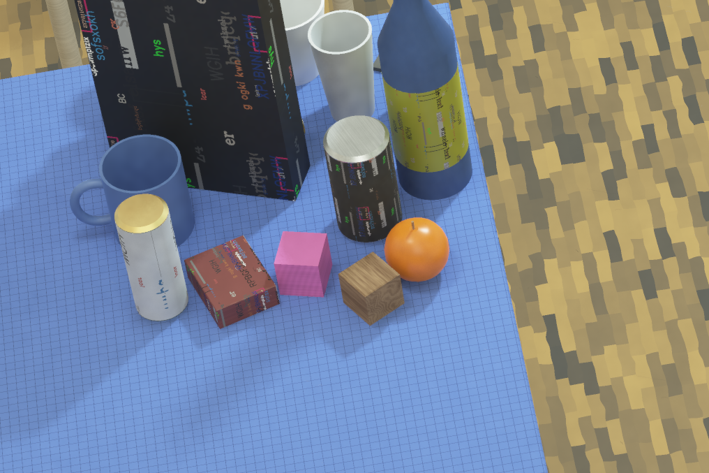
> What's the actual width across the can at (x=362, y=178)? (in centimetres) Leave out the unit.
7
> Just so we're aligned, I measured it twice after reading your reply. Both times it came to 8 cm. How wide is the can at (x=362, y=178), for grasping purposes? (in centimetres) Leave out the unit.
8
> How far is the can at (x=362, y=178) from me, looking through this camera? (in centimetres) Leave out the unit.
428
